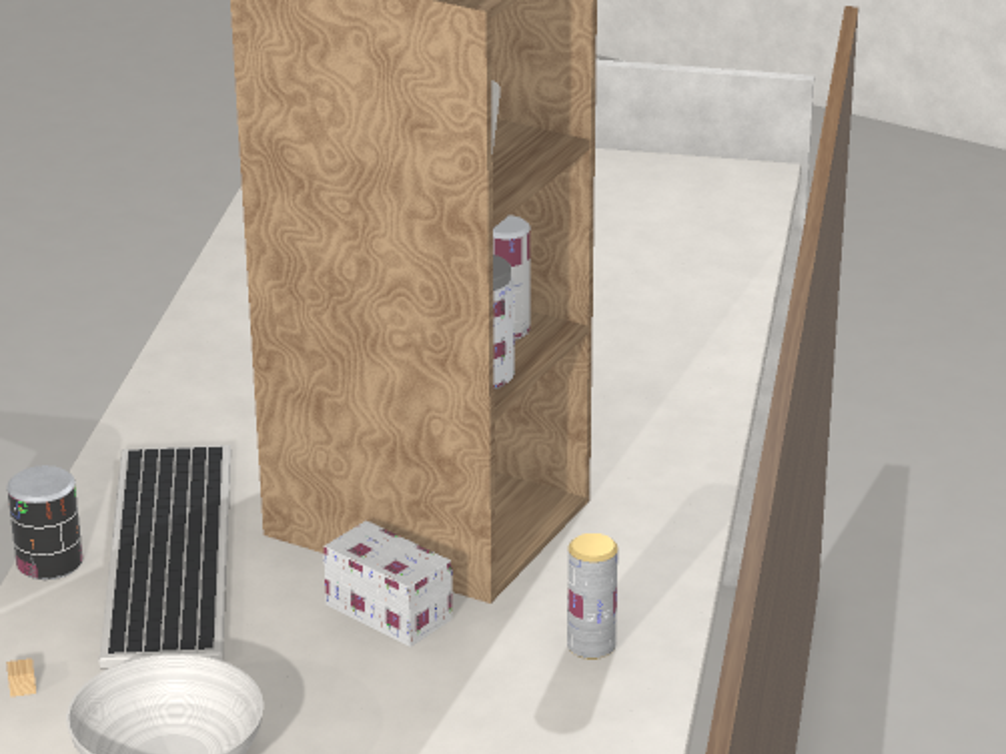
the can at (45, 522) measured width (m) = 0.07
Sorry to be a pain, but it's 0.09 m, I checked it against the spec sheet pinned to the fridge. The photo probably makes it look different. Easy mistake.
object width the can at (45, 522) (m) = 0.09
